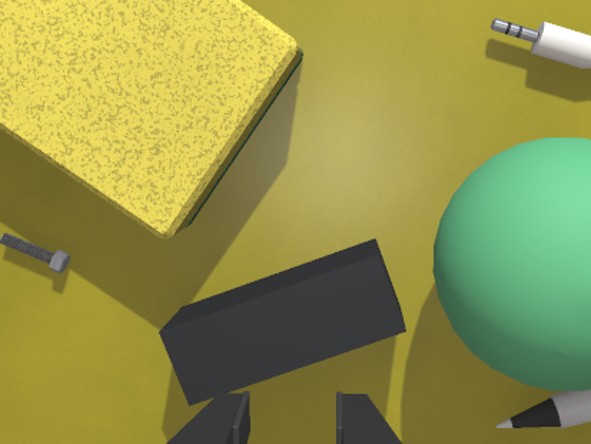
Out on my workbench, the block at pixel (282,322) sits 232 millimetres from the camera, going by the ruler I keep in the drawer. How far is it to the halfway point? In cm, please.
11.6 centimeters
